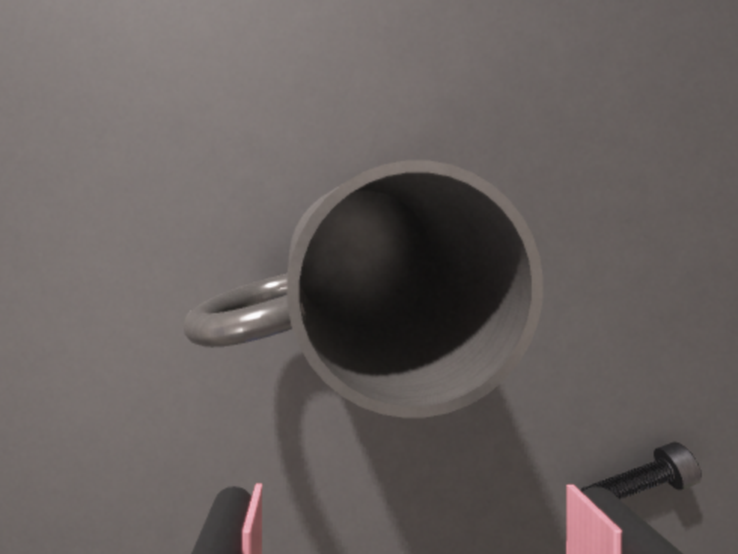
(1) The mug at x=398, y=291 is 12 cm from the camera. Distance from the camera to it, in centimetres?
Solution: You said it's 12 cm.
